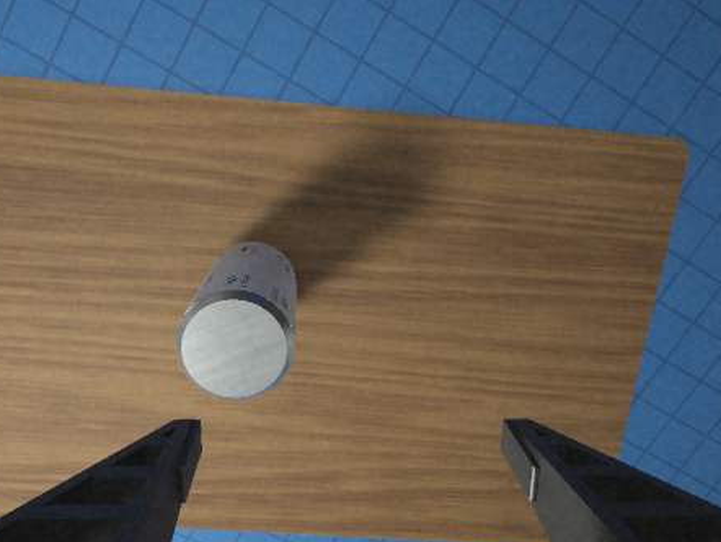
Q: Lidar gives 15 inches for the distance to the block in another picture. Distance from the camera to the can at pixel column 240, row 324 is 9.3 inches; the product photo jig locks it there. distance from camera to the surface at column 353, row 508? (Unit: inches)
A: 15.3
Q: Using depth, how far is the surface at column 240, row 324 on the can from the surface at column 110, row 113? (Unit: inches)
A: 6.2
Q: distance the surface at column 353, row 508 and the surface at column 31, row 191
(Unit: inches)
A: 11.6
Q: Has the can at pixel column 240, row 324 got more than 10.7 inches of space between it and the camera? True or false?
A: false
